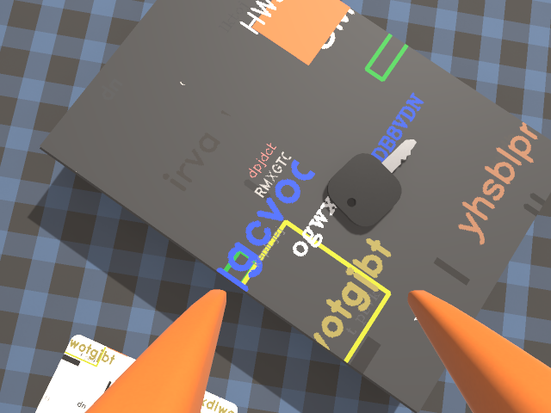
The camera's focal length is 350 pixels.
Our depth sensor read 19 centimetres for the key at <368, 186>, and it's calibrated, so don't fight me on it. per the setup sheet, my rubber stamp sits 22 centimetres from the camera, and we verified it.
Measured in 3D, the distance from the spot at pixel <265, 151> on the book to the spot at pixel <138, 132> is 7 centimetres.
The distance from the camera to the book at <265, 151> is 19.4 centimetres.
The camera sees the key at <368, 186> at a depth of 19 centimetres.
